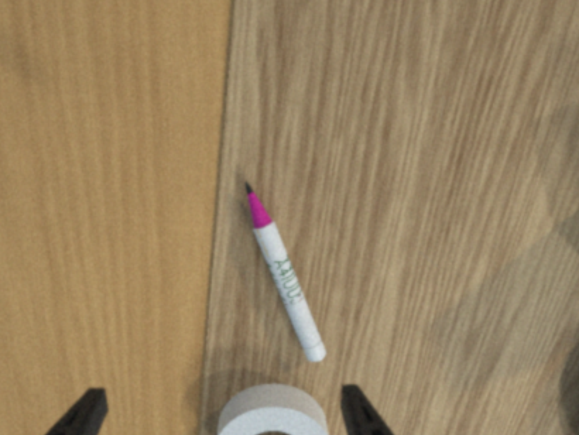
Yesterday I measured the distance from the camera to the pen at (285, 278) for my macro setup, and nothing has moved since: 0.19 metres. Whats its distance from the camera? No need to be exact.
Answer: 0.19 metres
